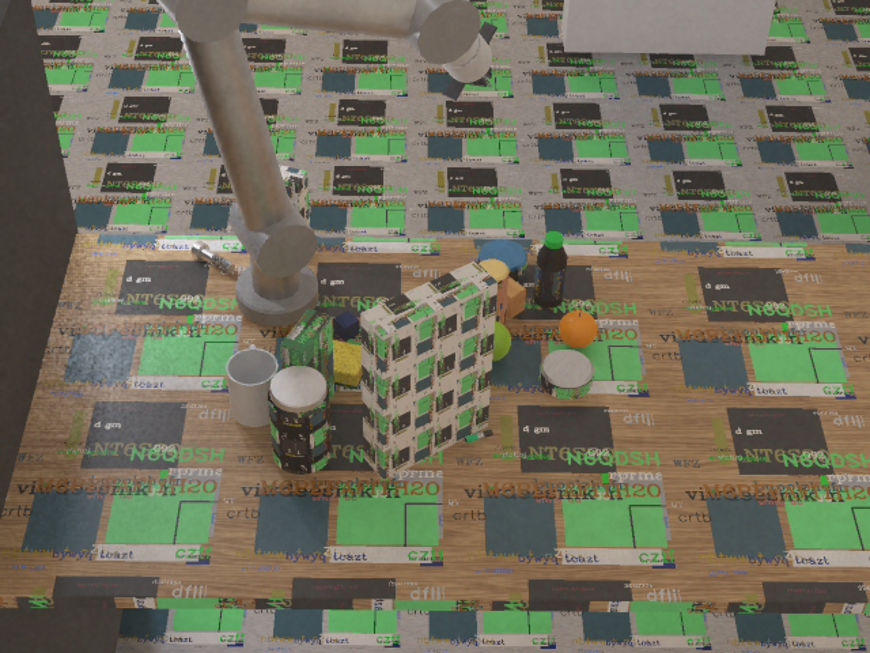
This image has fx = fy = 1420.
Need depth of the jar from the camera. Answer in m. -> 2.04 m
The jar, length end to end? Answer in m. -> 0.17 m
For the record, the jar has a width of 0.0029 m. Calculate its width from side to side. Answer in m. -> It looks closer to 0.09 m, so I'd double-check that 0.0029 m.
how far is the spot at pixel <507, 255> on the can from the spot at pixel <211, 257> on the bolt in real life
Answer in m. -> 0.51 m
